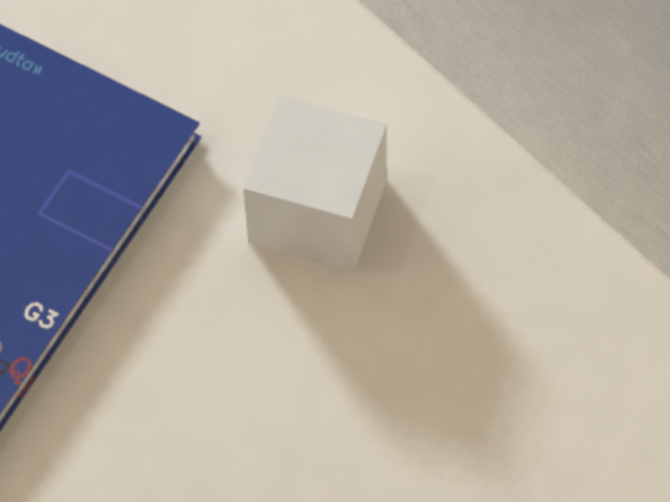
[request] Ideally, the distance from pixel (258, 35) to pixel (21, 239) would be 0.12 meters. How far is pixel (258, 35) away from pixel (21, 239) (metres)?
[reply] 0.102 meters
